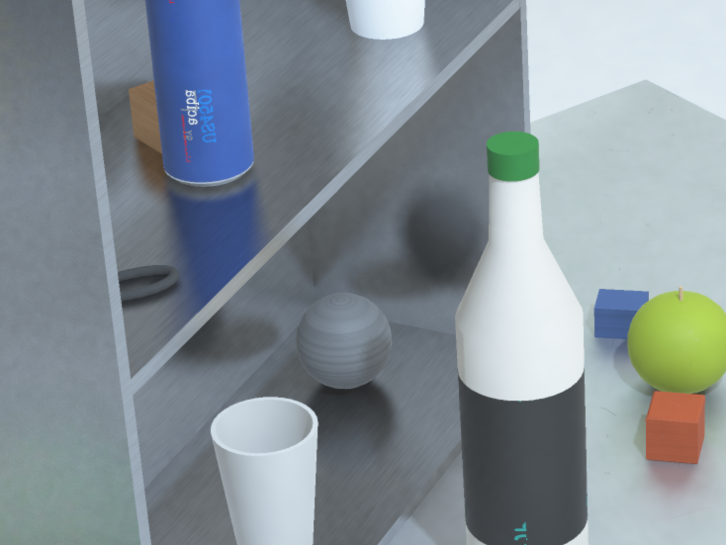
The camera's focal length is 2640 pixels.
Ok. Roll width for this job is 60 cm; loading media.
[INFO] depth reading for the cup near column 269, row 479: 161 cm
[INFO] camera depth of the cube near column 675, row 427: 174 cm
